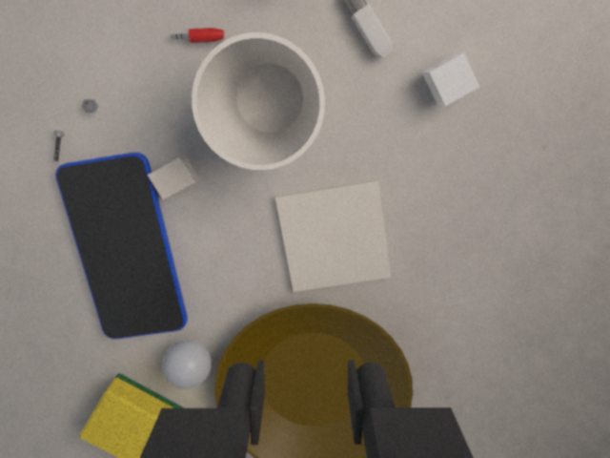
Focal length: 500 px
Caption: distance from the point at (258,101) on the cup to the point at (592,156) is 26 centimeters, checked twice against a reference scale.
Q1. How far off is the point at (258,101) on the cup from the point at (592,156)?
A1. That's given as 26 centimeters.

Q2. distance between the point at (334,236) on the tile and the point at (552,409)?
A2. 25.9 centimeters

